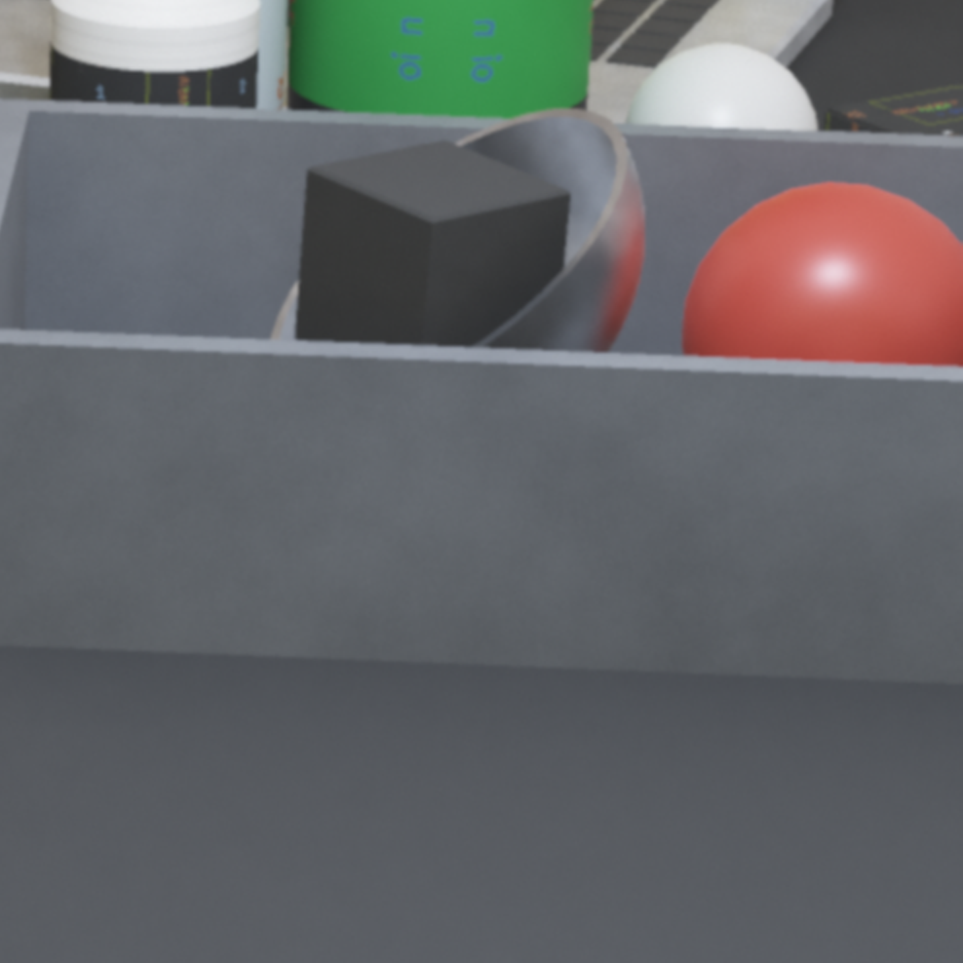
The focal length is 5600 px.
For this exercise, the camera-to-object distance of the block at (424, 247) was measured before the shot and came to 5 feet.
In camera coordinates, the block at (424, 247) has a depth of 5 feet.
